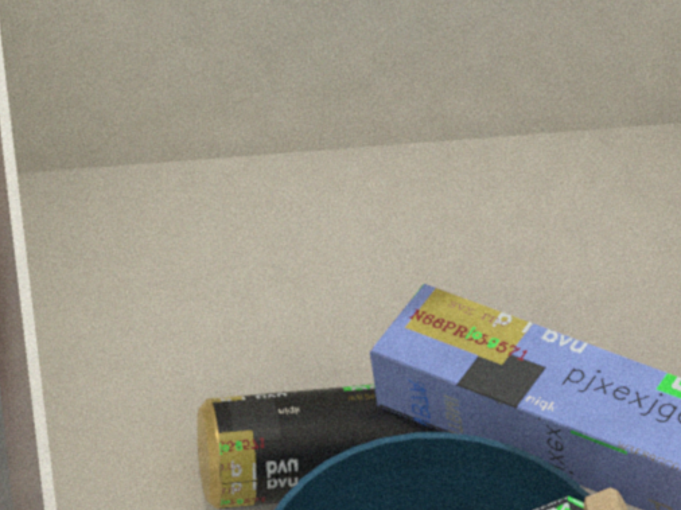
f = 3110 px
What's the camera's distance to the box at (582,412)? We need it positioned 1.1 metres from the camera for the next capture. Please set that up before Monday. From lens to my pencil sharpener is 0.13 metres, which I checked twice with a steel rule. The box at (582,412) is at a depth of 1.41 metres.
